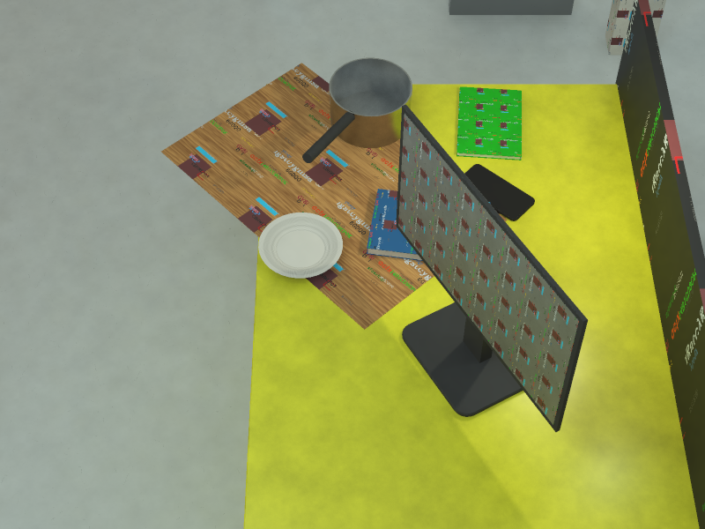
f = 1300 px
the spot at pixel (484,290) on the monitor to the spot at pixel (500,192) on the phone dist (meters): 0.47
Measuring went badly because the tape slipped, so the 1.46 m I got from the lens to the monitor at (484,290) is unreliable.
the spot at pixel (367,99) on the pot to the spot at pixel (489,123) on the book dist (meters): 0.26
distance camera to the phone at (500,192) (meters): 2.58
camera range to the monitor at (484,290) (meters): 2.15
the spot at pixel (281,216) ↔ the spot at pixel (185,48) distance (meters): 1.39
